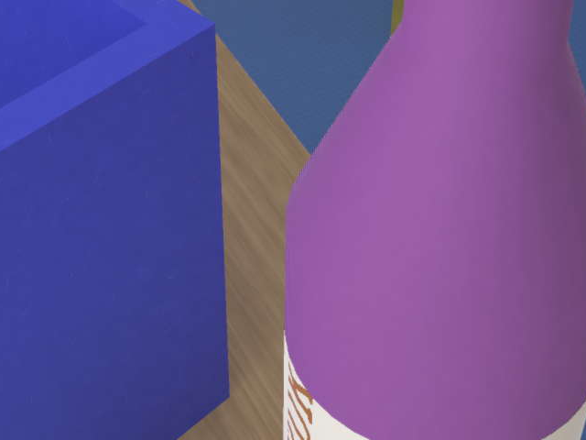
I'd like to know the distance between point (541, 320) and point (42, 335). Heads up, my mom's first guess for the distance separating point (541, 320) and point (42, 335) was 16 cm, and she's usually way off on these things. 17 cm
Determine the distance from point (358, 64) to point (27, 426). 143.8 cm
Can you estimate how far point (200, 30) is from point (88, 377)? 11.7 cm
